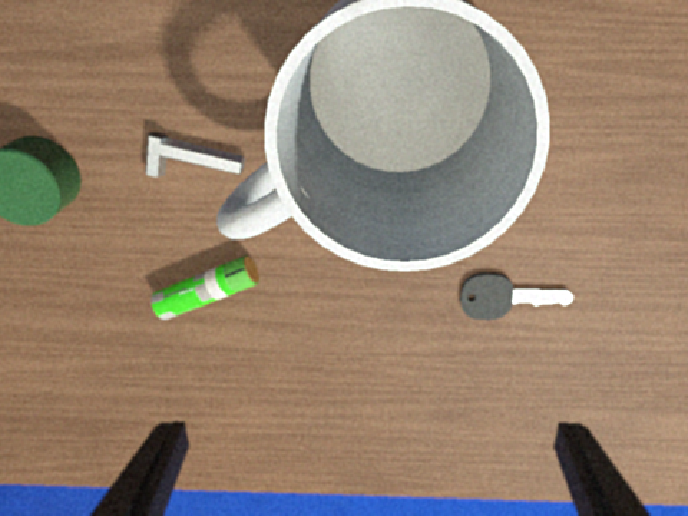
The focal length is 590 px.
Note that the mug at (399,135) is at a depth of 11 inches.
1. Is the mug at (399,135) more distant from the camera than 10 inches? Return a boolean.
true
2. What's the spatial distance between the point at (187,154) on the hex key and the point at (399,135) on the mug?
4 inches
